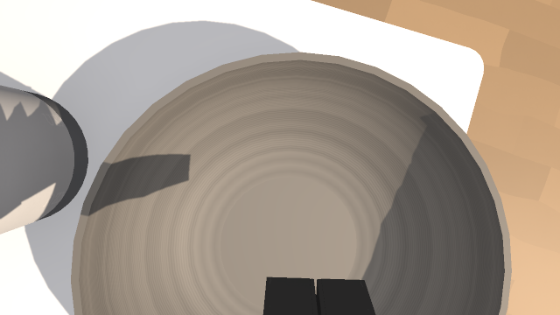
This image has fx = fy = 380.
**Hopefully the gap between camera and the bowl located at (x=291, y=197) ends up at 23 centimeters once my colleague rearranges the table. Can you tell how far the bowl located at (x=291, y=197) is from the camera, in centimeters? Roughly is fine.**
approx. 20 centimeters

